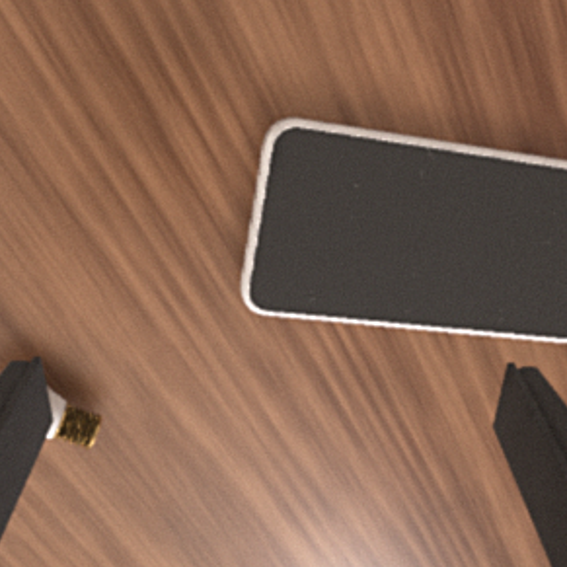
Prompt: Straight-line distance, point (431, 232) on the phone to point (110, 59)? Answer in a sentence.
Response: In the real scene, point (431, 232) on the phone and point (110, 59) are separated by 12.1 centimeters, point to point.

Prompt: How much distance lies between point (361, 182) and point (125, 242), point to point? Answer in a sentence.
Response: The distance from point (361, 182) to point (125, 242) is 8.3 centimeters.

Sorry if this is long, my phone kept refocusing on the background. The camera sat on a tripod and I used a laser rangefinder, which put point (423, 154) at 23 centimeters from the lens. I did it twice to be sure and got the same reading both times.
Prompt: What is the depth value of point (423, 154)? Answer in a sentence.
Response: In camera coordinates, point (423, 154) has a depth of 23 centimeters.

